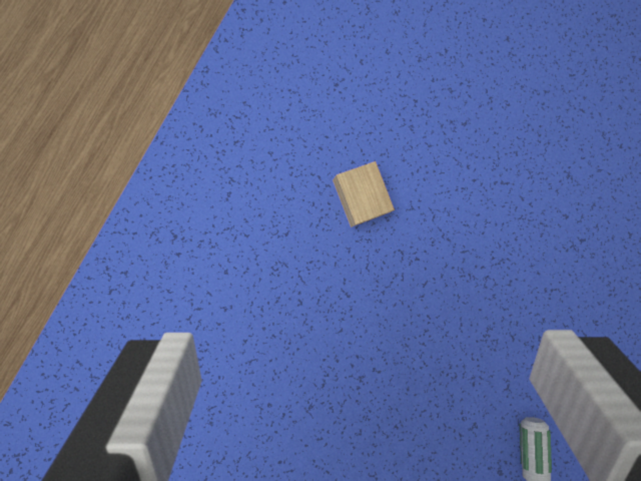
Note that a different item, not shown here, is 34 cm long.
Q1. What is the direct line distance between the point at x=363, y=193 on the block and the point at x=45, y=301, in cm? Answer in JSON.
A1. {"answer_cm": 104}

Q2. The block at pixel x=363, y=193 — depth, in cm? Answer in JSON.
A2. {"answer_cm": 28.9}

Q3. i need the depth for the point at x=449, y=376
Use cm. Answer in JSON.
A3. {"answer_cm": 30.5}

